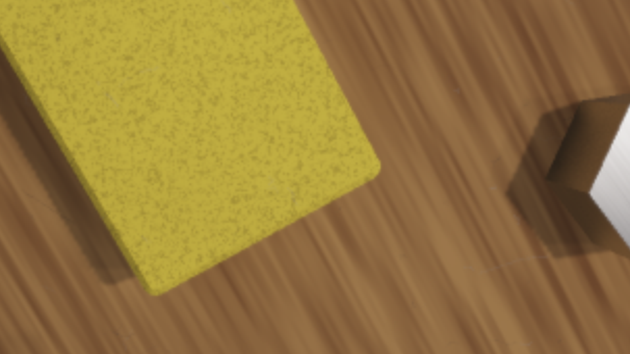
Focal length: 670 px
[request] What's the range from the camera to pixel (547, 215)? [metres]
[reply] 0.196
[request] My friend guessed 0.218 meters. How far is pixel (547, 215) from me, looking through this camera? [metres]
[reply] 0.196
